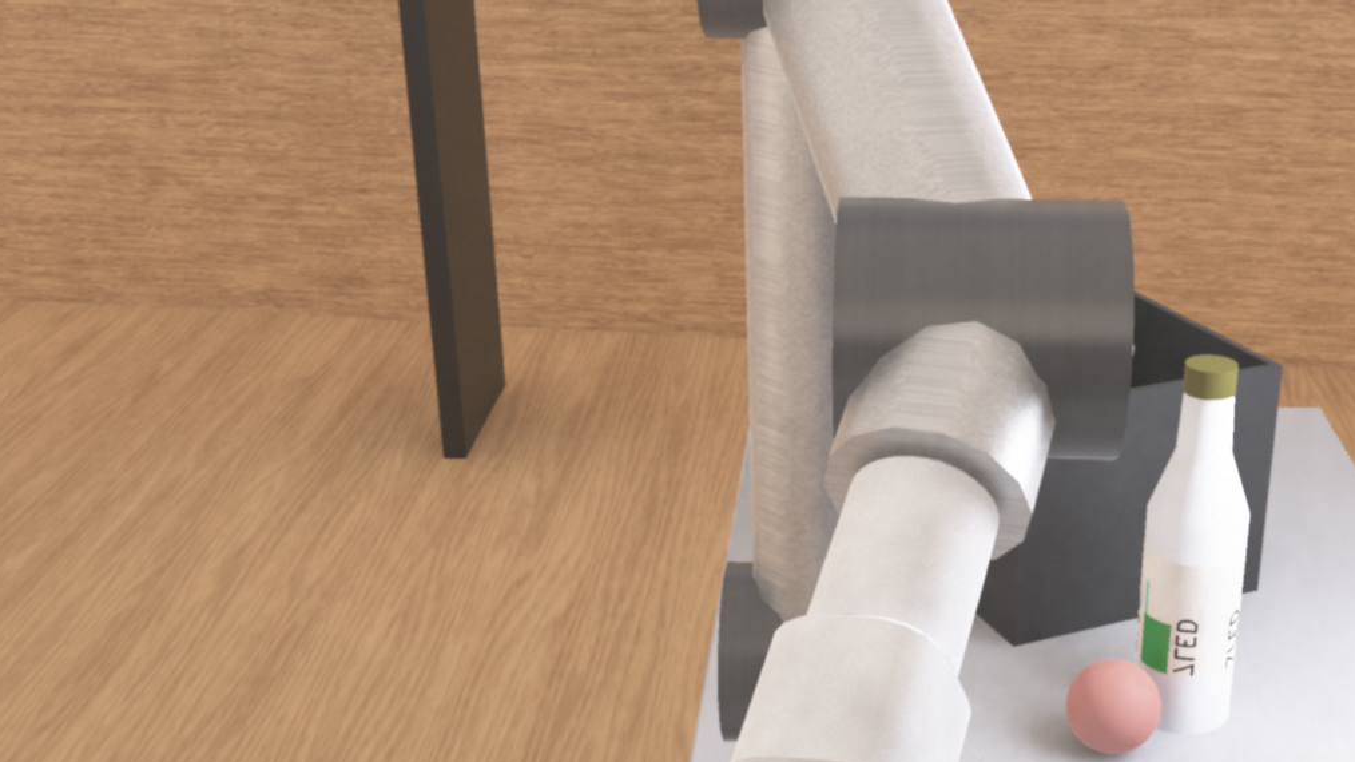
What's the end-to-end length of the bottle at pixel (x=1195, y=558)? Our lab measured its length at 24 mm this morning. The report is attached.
It looks closer to 23.7 centimeters, so I'd double-check that 24 mm.
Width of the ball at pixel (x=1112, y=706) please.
about 5.6 centimeters
